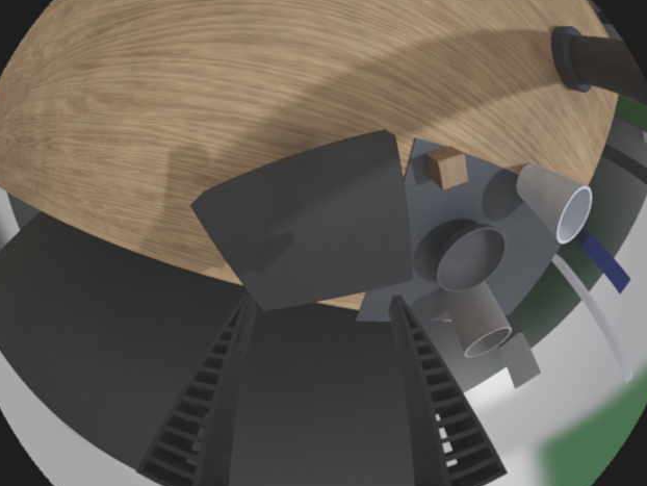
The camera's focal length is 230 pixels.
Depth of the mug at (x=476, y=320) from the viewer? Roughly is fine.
~23 cm

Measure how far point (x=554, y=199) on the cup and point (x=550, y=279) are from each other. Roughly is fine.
~249 cm

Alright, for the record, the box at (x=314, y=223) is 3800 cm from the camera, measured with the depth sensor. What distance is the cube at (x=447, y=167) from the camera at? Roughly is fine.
~17 cm

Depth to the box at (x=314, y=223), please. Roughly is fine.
3800 cm can't be right. It looks like about 20 cm.

